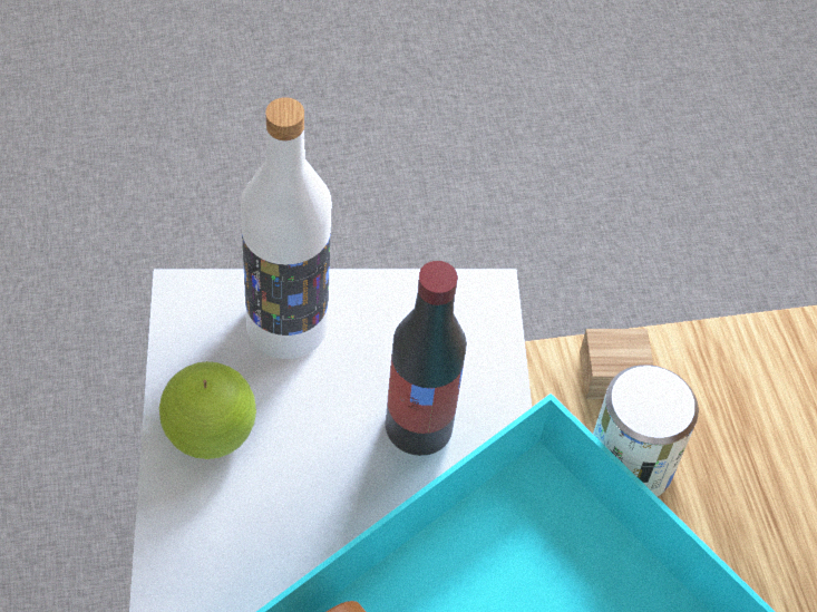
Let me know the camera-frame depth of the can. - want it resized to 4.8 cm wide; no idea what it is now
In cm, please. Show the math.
Actual span ≈ 7.1 cm
Opposite edges: (601, 407), (687, 443)
Apparent span = √((687 - 601)² + (443 - 407)²) = 93 px
Focal length ≈ 1490 px
Distance from the camera = focal length × actual span / apparent span = 1490 × 7.1 / 93 = 113.8 cm
